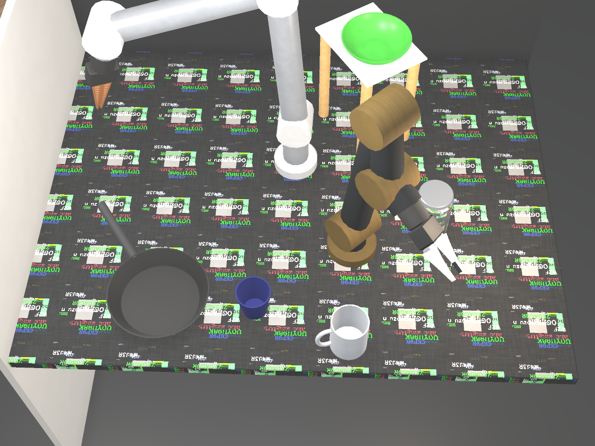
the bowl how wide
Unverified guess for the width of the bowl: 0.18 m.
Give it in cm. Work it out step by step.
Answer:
Distance ≈ 202.3 cm
Edge pixels: (341, 38), (411, 38)
Apparent size = 411 - 341 = 70 px
Focal length ≈ 850 px
Physical size = distance · apparent size / focal length = 202.3 · 70 / 850 = 16.7 cm
